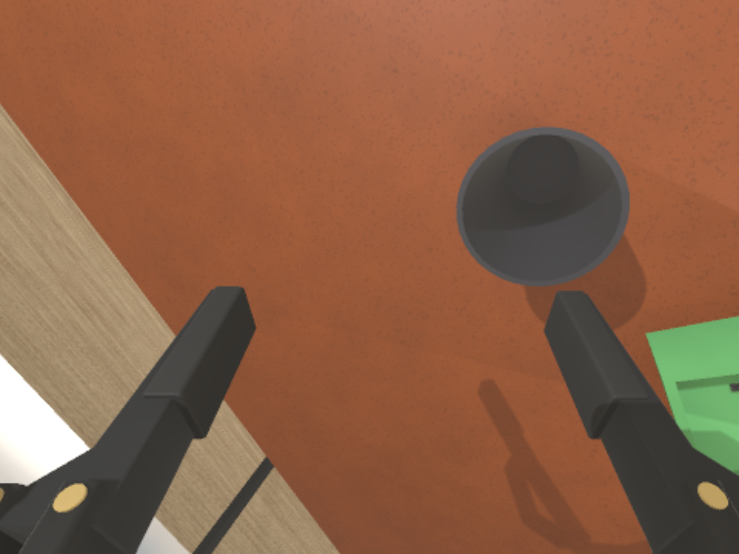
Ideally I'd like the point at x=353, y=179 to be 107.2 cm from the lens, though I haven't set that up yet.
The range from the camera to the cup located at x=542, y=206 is 24.2 cm.
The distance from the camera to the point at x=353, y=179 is 30.6 cm.
